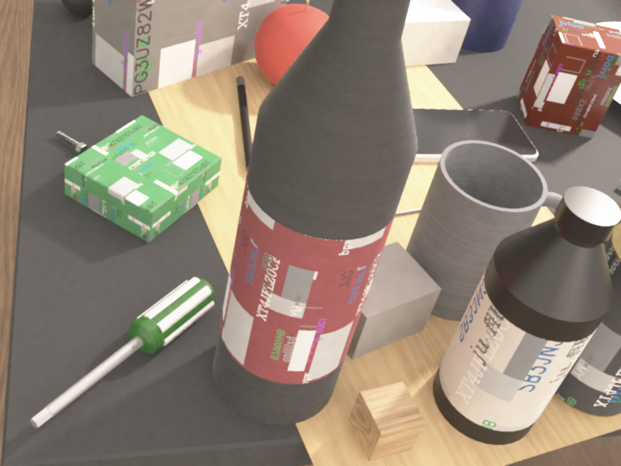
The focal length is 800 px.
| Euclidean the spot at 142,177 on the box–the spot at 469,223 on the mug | 22.7 cm |
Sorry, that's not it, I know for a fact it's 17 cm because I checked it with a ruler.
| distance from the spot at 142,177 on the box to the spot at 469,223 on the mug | 17 cm |
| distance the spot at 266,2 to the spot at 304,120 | 31.2 cm |
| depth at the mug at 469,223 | 37.5 cm |
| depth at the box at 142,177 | 42 cm |
